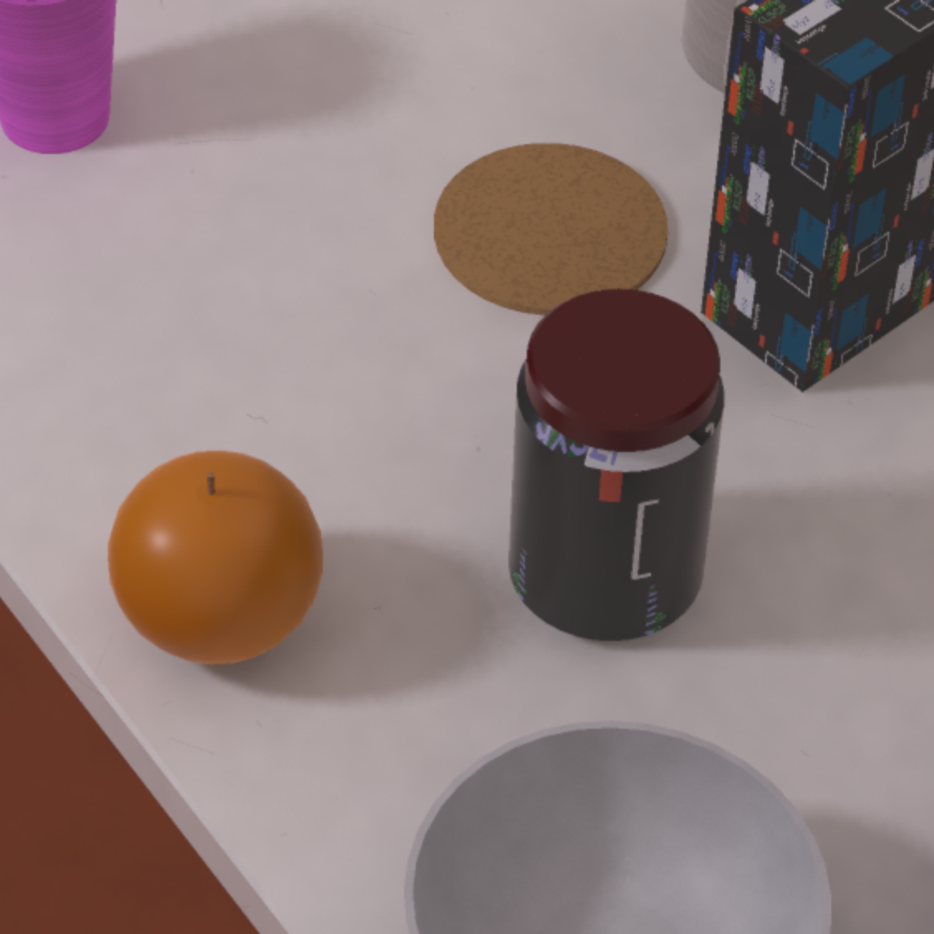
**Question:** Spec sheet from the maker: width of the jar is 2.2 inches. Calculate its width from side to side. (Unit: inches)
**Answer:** 2.2 inches.

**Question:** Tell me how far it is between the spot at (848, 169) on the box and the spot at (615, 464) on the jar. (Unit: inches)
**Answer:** About 5 inches.

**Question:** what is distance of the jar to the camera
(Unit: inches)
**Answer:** About 34.1 inches.

